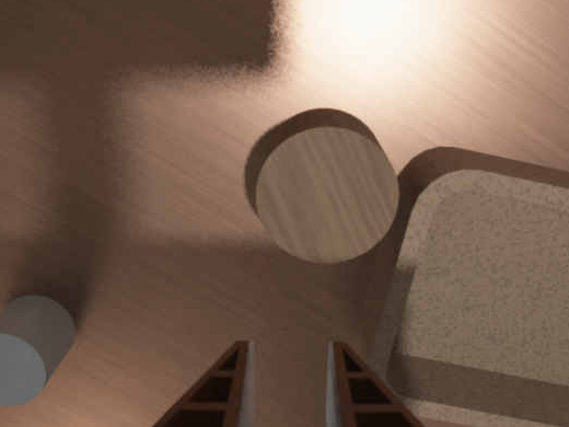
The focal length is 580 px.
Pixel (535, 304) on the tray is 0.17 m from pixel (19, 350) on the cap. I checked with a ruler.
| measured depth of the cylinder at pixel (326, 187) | 0.159 m |
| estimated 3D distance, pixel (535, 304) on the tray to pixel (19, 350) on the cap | 0.17 m |
